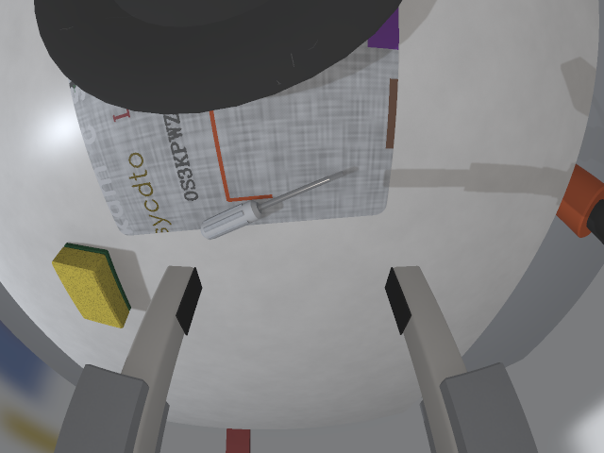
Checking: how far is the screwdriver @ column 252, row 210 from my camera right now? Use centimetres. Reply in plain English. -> It's roughly 17.8 cm from the lens.
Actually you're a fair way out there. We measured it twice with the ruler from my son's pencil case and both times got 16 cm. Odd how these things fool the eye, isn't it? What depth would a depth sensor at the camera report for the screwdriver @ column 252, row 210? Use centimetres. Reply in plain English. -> 16 cm.
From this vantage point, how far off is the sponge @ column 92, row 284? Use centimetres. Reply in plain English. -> That's 17.1 cm.
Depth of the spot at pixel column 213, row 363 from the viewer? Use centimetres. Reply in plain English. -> Depth: 31.1 cm.
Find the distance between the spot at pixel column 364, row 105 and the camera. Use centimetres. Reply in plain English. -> The camera is 13.8 cm from the spot at pixel column 364, row 105.
